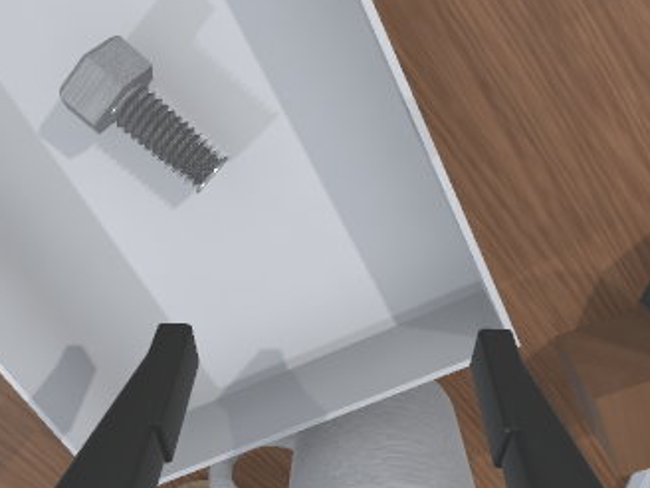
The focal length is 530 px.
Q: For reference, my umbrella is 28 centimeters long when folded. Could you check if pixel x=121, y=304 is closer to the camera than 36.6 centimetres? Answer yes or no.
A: Yes.
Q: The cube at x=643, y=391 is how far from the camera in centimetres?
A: 21.3 centimetres.
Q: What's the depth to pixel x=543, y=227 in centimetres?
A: 23.6 centimetres.
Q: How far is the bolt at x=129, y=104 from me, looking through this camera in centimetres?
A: 19.7 centimetres.
